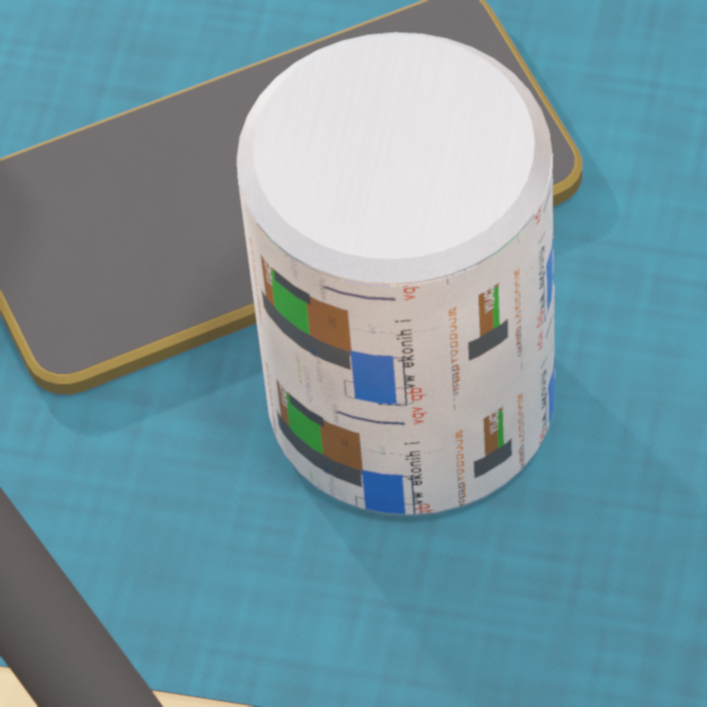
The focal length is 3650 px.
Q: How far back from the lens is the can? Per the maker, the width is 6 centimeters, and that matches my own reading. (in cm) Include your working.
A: Actual span = 6.0 cm (your figure)
Opposite edges: (253, 287), (553, 260)
Span in the image = √((553 - 253)² + (287 - 260)²) = 301 px
Distance from the camera = focal length · actual span / span in the image = 3650 · 6.0 / 301 = 72.8 cm
